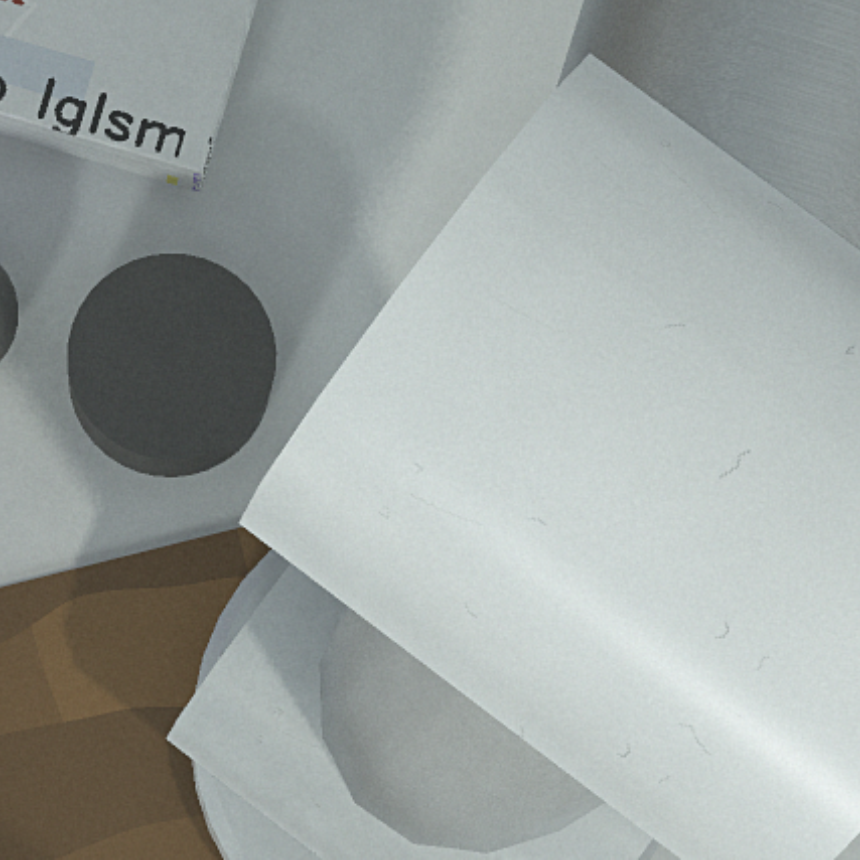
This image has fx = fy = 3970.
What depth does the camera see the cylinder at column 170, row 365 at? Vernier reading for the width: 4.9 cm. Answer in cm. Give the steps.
True size ≈ 4.9 cm (as stated)
Opposite edges: (67, 365), (274, 365)
Apparent size = 274 - 67 = 207 px
Distance = focal length · true size / apparent size = 3970 · 4.9 / 207 = 94.0 cm
